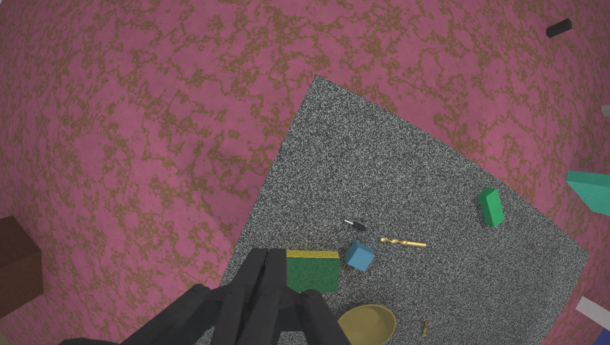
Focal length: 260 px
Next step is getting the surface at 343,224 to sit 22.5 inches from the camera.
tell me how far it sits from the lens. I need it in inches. 17.5
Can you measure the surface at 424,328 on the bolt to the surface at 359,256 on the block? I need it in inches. 10.5
